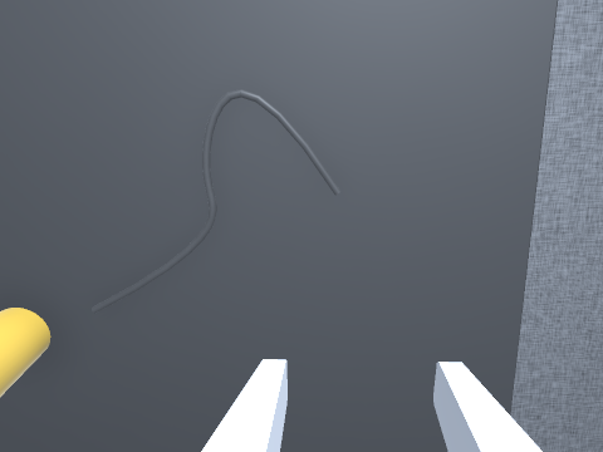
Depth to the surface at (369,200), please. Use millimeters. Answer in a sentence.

The distance from the camera to the surface at (369,200) is 313 mm.

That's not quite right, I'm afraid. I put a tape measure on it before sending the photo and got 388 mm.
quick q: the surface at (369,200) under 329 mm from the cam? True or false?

False.

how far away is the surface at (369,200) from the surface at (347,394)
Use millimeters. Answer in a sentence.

The 3D distance between the surface at (347,394) and the surface at (369,200) comes to 236 mm.

